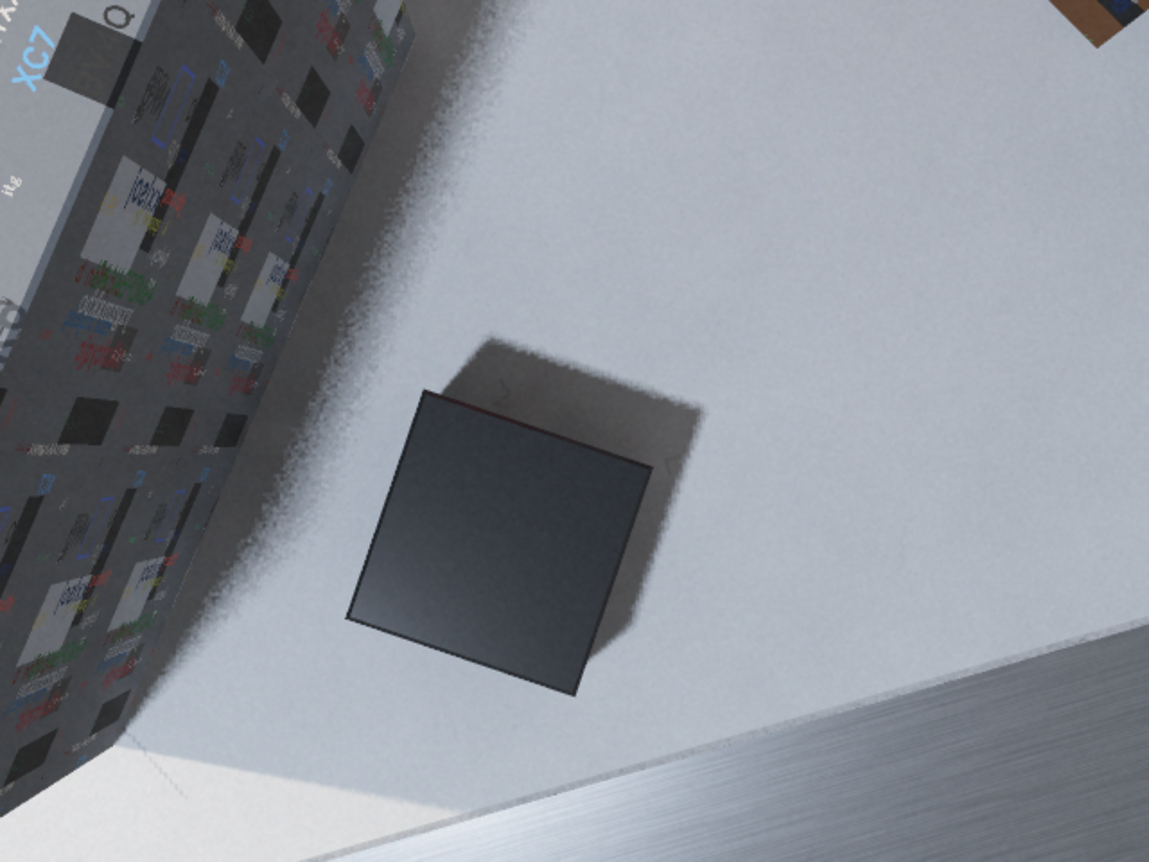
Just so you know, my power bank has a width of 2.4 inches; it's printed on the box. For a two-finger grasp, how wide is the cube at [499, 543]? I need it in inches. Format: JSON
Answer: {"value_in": 1.7}
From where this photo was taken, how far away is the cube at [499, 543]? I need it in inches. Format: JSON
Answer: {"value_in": 15.1}
